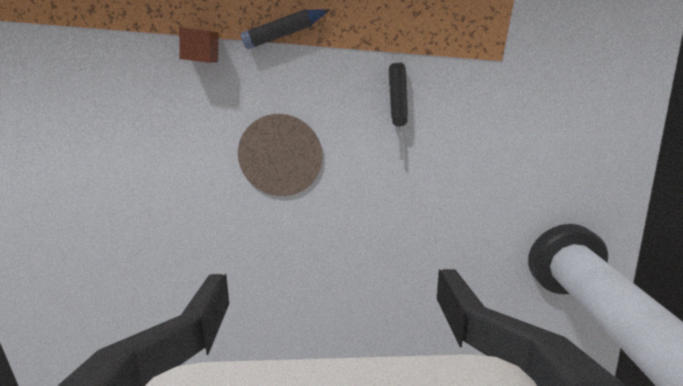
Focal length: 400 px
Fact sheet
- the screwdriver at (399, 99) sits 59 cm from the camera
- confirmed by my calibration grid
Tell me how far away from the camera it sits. That's given as 59 cm.
